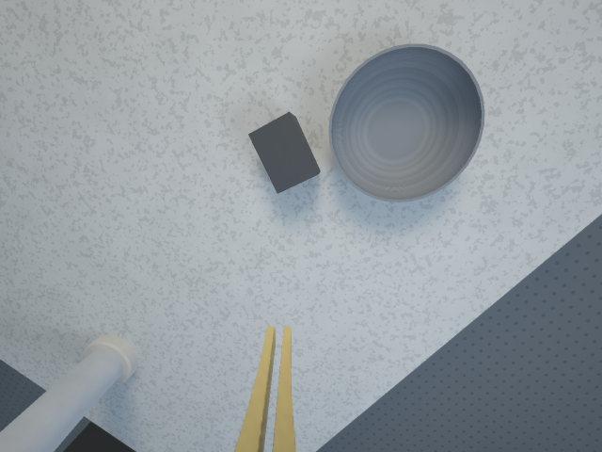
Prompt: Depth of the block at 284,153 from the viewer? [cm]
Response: 30.7 centimetres

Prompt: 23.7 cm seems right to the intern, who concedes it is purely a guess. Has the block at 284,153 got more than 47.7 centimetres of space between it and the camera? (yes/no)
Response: No

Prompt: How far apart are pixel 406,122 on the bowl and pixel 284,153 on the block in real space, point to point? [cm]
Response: 15.1 centimetres

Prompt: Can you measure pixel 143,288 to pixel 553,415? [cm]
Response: 174.2 centimetres

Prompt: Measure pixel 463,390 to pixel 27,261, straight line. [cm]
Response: 158.5 centimetres

